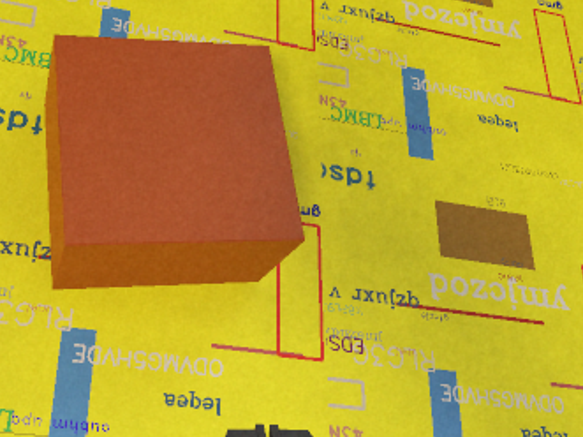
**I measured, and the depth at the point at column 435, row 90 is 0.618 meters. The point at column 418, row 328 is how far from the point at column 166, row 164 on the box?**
0.224 meters.

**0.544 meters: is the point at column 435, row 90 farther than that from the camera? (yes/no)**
Yes.

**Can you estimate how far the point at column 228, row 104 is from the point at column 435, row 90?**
0.241 meters.

